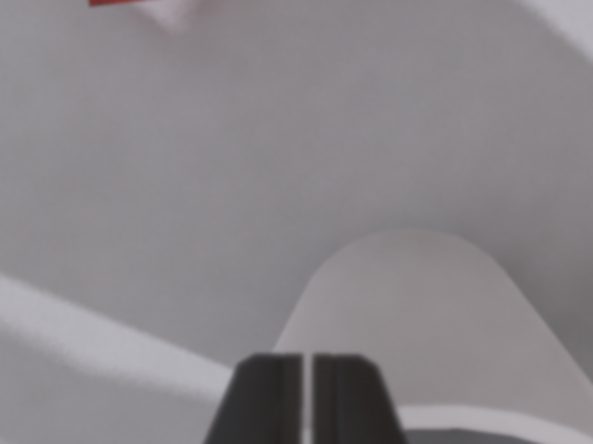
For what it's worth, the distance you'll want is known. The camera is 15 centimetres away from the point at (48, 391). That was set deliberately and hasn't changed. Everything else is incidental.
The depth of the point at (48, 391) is 15 centimetres.
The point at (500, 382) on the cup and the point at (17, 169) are 9 centimetres apart.
